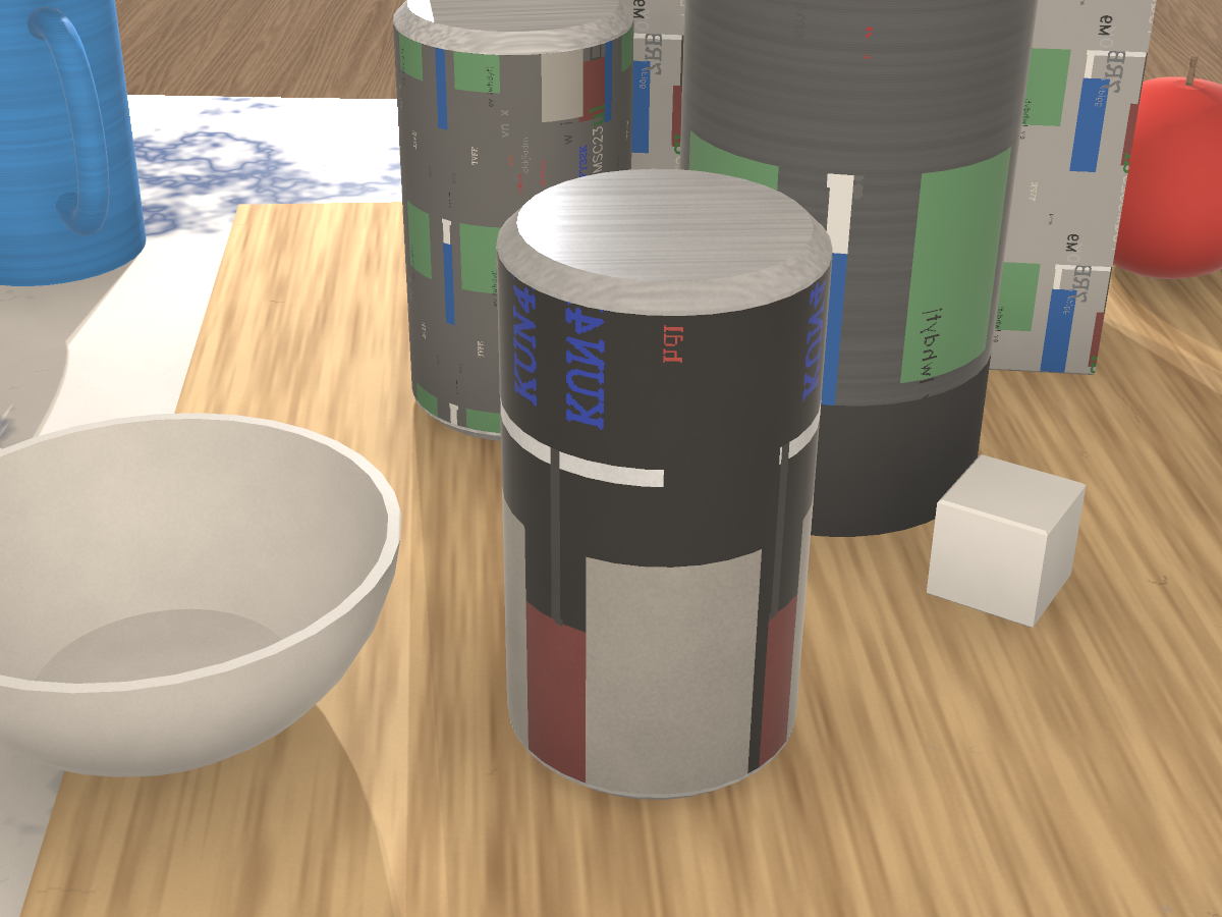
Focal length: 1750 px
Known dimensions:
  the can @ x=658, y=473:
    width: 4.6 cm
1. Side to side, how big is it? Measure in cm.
4.6 cm.
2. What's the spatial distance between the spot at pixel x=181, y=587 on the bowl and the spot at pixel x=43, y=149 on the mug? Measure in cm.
Approximately 16.3 cm.
